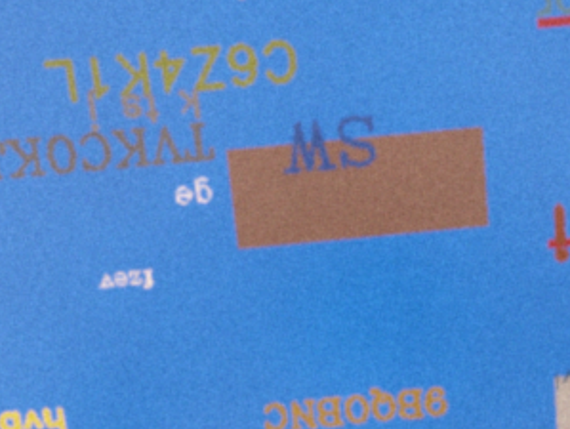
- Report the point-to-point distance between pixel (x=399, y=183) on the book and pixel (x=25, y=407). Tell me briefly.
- Close to 6.4 centimetres.
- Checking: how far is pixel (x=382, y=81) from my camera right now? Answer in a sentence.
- I'd say 14 centimetres.
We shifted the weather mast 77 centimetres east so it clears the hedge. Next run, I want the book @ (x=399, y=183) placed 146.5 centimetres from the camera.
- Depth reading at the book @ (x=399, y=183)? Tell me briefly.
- Depth: 14.3 centimetres.
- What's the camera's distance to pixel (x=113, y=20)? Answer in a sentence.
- It's 14 centimetres away.
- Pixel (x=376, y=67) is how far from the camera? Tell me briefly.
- Roughly 14 centimetres from the viewpoint.
